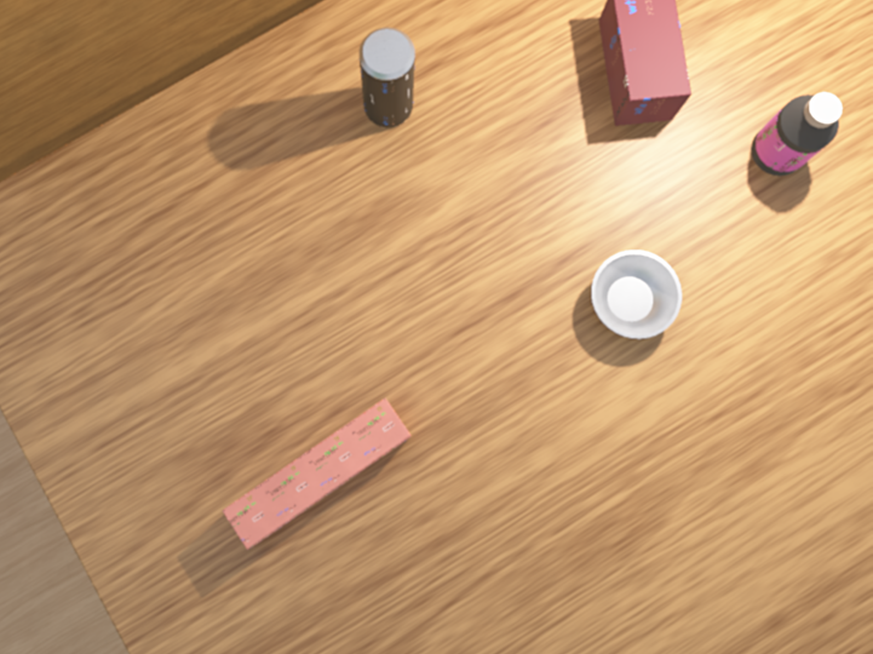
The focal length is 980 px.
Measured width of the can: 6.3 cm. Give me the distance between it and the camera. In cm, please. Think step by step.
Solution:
Actual size ≈ 6.3 cm, as given
Opposite edges: (361, 78), (413, 78)
Size in the image = 413 - 361 = 52 px
Depth = focal length * actual size / size in the image = 980 * 6.3 / 52 = 118.7 cm
